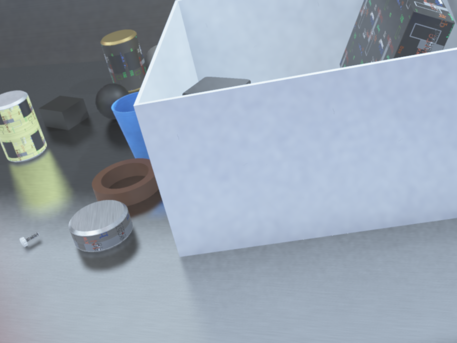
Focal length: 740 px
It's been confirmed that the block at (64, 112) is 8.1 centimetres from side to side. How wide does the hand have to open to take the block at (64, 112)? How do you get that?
True size = 8.1 cm (given)
So the width is 8.1 cm.
